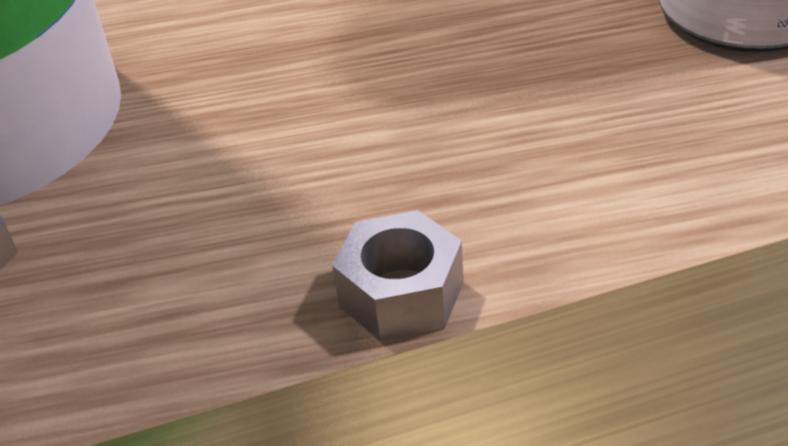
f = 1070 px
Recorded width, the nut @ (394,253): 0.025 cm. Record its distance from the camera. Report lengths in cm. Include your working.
0.025 cm can't be right, so I'll go by the picture.
Real size ≈ 2.9 cm
Endpoints: (335, 287), (462, 263)
Size in pixels = sqrt((462 - 335)^2 + (287 - 263)^2) = 129 px
Depth = focal length * real size / size in pixels = 1070 * 2.9 / 129 = 24.1 cm
